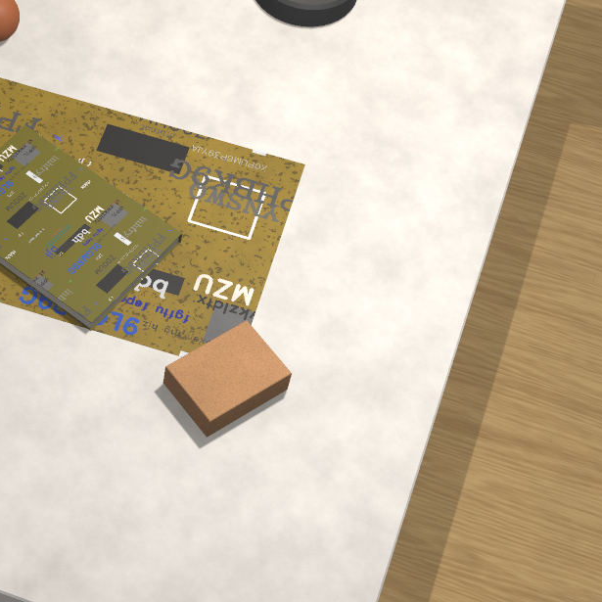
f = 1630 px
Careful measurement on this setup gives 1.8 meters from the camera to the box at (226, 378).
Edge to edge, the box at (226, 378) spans 0.12 meters.
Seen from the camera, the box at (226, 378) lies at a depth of 1.8 meters.
